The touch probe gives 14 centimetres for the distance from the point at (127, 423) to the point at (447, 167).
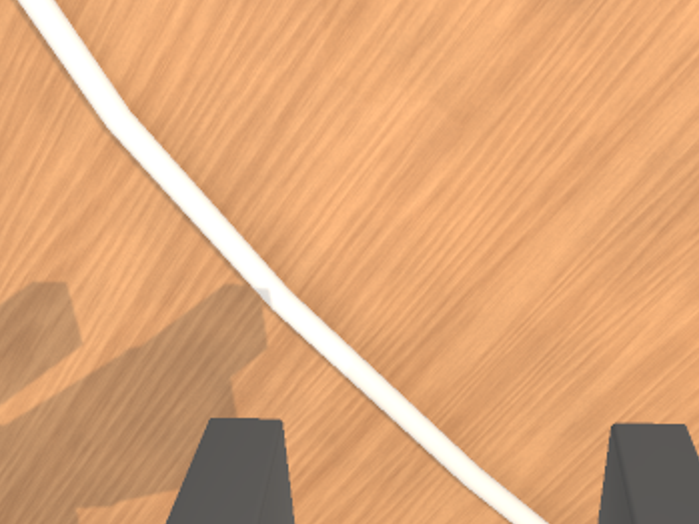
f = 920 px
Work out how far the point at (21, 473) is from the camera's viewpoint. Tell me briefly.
Depth: 33 centimetres.
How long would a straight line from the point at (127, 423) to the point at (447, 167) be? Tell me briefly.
14 centimetres, going by the figure you gave.
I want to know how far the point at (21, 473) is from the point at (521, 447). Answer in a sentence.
I get 17 centimetres.
